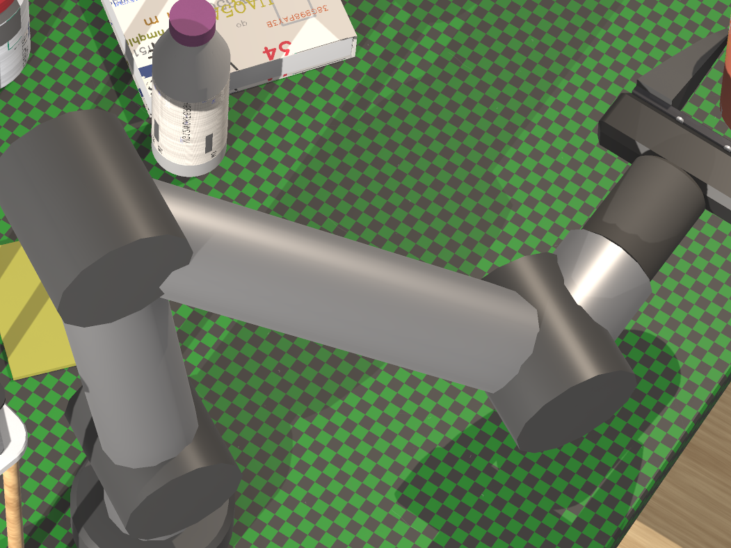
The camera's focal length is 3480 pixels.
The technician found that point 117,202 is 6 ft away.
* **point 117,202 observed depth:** 6 ft.
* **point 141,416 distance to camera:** 6.7 ft.
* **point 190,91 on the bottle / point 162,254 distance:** 1.5 ft.
